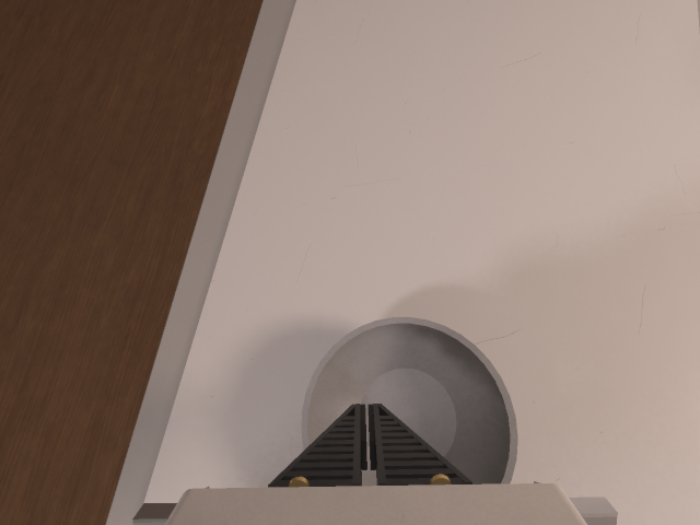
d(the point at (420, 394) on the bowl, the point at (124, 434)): 1111 mm
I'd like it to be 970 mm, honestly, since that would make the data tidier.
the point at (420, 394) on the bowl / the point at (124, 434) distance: 1111 mm
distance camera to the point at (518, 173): 229 mm
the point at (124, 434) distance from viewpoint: 1017 mm
